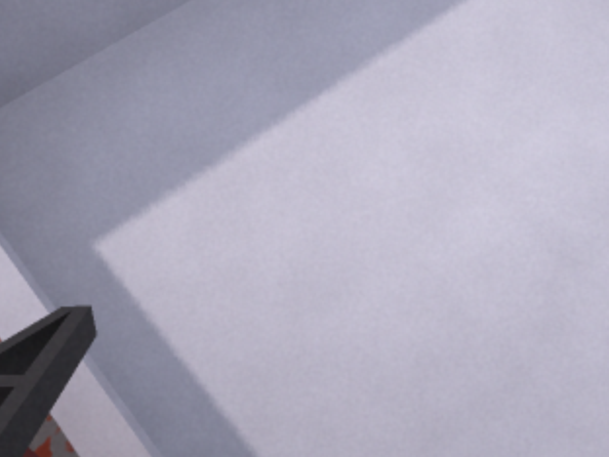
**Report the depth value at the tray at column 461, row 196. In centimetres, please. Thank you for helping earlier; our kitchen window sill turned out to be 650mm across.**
18 centimeters.

